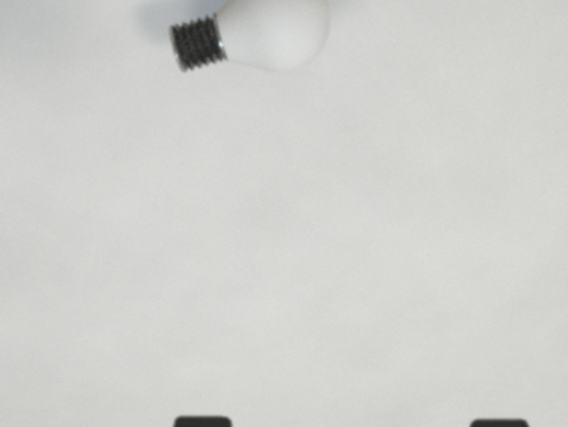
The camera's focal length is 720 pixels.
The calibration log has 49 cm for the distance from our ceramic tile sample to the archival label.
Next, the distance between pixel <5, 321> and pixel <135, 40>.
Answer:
Approx. 12.5 cm
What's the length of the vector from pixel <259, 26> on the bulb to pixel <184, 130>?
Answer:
Approx. 5.3 cm
